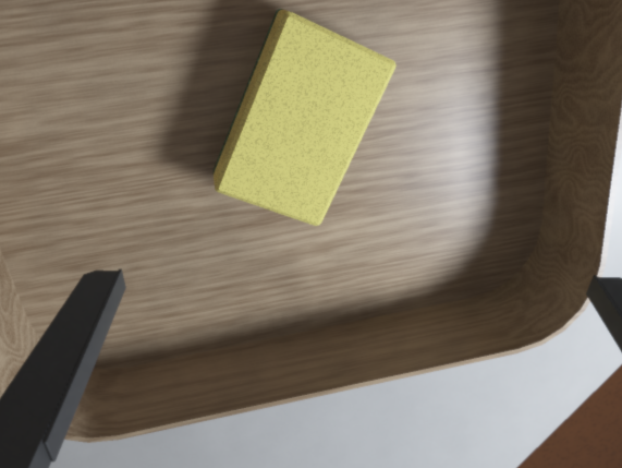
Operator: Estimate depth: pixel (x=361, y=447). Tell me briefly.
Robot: Its depth is about 38.6 centimetres.
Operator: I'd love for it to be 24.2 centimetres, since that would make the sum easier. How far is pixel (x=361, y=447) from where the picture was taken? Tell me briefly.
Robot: Estimated at 38.6 centimetres.
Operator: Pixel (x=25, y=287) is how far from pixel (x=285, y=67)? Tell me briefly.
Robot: roughly 17.7 centimetres
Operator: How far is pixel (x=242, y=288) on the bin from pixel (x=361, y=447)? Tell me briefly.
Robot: Somewhere around 15.7 centimetres.
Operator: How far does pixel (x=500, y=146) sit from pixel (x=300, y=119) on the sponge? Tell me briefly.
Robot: Looks like 12.2 centimetres.
